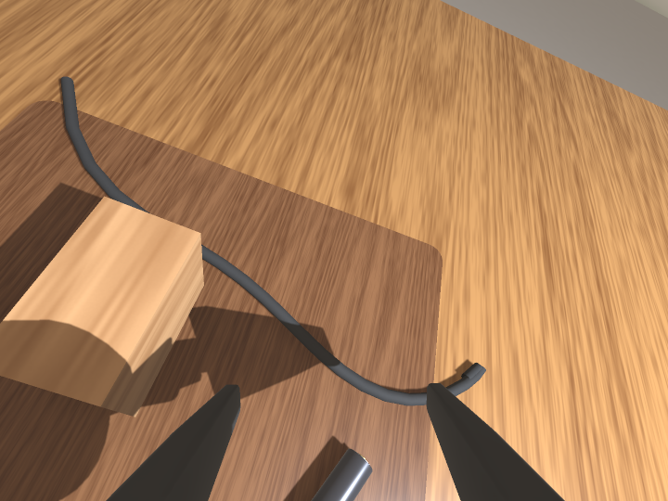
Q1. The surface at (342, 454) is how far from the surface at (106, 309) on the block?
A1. Around 4.8 in.

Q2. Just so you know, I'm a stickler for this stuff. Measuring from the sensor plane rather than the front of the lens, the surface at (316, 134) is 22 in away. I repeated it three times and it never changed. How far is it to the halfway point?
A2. 11 in.

